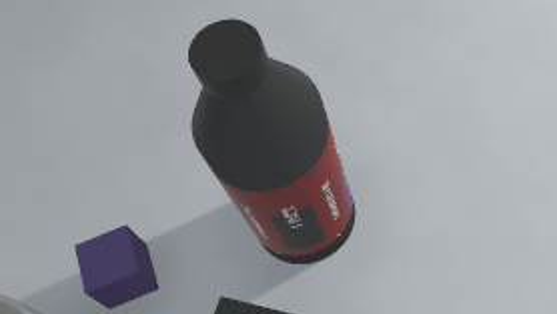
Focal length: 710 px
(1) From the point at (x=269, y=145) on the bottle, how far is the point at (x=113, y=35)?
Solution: 264 mm
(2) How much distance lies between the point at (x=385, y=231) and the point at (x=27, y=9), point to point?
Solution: 328 mm
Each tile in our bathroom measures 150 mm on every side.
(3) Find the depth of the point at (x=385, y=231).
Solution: 415 mm
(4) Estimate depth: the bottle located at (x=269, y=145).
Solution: 311 mm
